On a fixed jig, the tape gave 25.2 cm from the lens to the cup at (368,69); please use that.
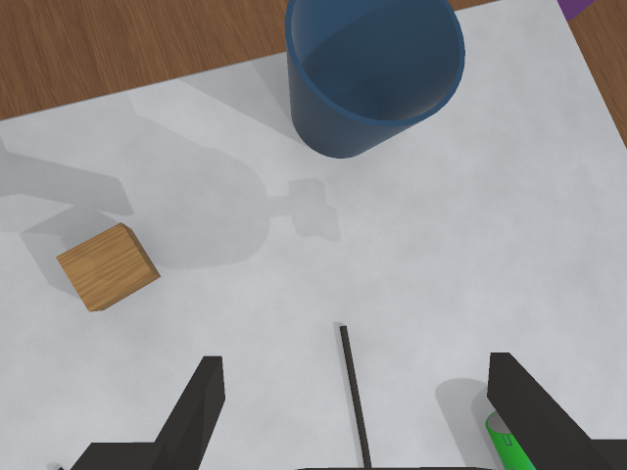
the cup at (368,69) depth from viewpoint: 25.2 cm
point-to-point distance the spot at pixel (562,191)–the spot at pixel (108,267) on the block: 30.8 cm
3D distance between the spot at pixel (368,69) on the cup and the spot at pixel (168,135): 13.6 cm
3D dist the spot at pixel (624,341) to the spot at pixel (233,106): 31.9 cm
